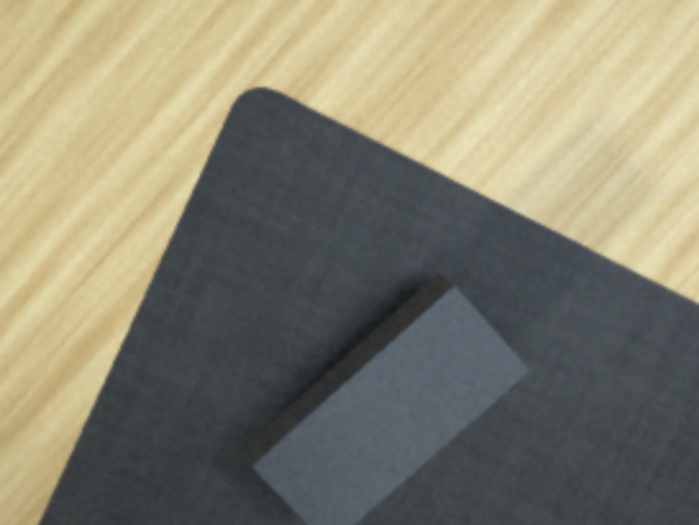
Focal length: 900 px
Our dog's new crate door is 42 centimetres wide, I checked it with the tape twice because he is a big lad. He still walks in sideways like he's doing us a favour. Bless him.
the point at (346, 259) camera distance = 29.7 centimetres
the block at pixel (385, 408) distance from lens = 26.7 centimetres
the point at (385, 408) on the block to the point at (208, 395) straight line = 6.7 centimetres
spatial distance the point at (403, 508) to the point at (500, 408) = 4.8 centimetres
